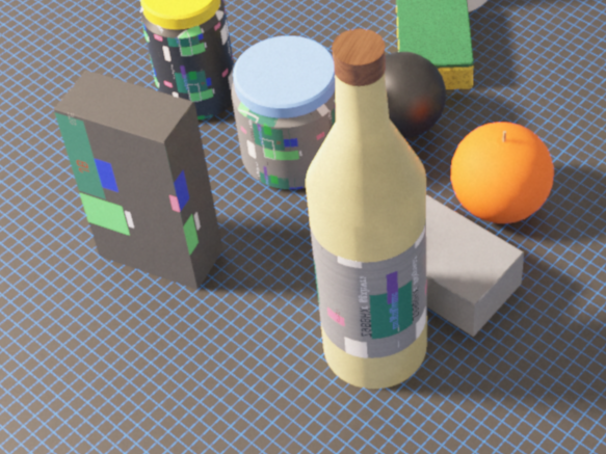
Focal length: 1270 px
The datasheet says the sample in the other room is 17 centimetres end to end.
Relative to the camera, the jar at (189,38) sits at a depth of 102.8 centimetres.
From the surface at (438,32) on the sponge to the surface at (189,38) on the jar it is 22.6 centimetres.
